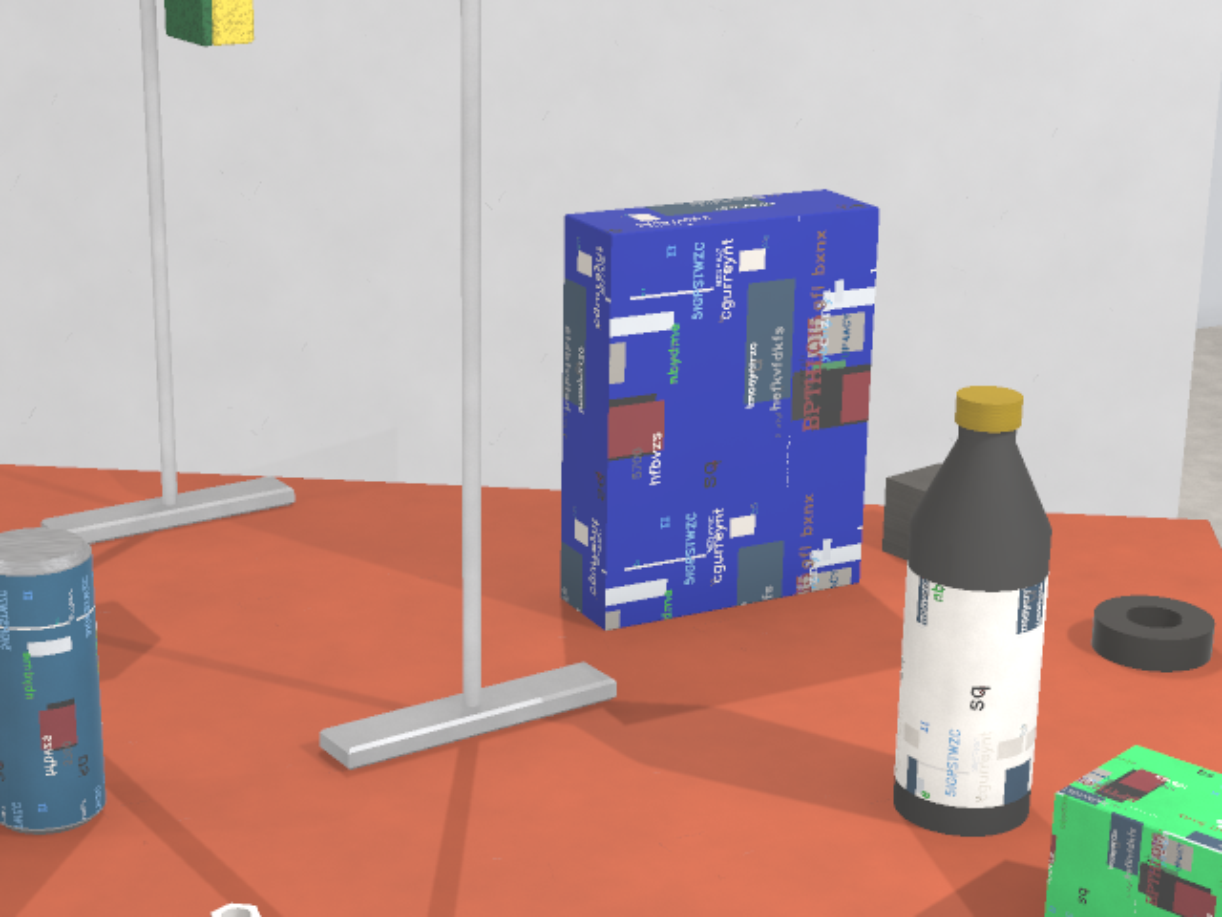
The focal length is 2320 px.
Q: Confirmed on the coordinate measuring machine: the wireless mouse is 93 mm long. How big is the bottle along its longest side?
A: approx. 211 mm
